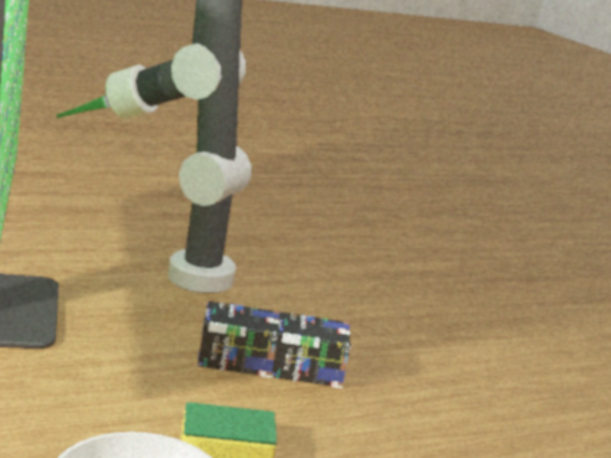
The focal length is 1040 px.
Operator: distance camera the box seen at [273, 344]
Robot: The box seen at [273, 344] sits about 138.7 cm away.
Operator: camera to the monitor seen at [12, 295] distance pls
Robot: Estimated at 148.5 cm.
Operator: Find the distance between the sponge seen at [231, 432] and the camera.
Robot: 119.7 cm, roughly.
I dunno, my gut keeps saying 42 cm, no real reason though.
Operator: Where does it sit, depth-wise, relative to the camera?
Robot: I'd estimate 119.7 cm.
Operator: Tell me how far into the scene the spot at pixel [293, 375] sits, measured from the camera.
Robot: Its depth is about 140.2 cm.
